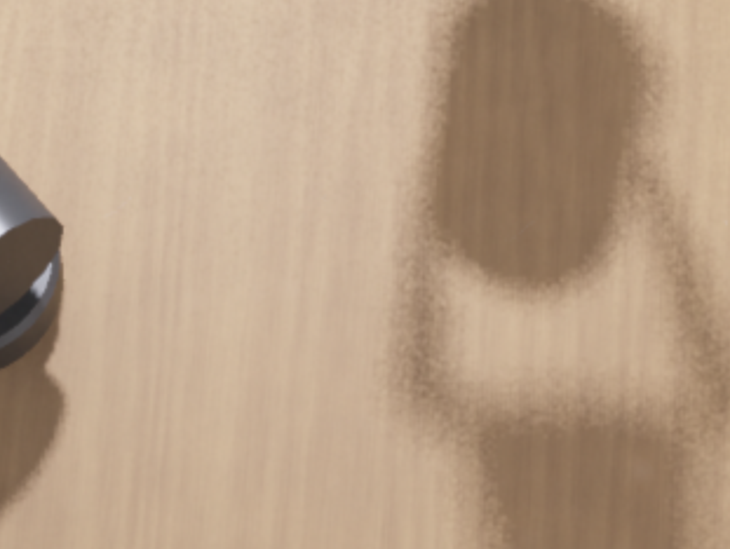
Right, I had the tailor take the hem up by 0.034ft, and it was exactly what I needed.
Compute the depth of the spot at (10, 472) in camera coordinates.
around 7.9ft
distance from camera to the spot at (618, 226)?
around 8.1ft
